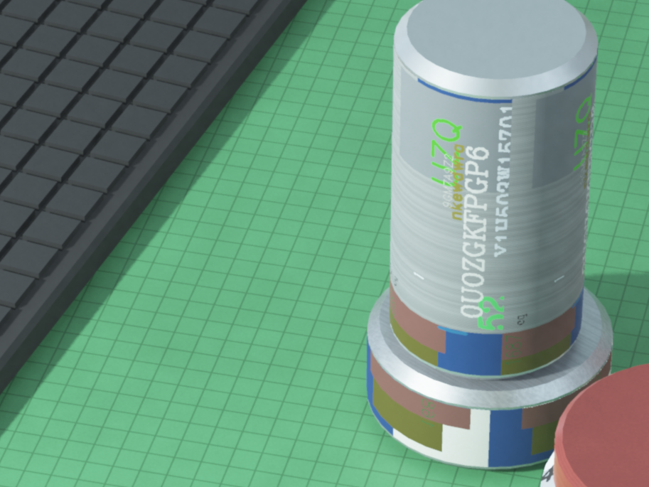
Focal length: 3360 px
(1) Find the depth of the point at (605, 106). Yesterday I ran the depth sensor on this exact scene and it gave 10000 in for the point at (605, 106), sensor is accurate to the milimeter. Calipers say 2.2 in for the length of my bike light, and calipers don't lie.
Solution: Roughly 52.3 in. The 10000 in figure must have the wrong number or unit.
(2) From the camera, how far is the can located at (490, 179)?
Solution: Around 42.5 in.
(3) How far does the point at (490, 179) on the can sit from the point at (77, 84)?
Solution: Around 10.9 in.
